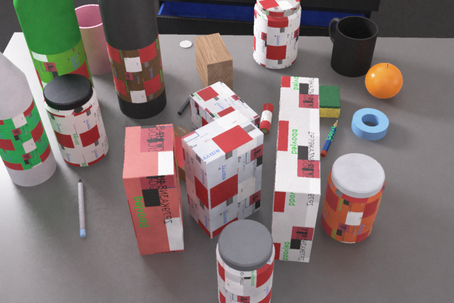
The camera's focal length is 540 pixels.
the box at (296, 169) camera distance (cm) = 69.8
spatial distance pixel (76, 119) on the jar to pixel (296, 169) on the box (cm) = 35.4
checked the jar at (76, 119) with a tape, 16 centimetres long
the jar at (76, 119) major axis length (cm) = 16
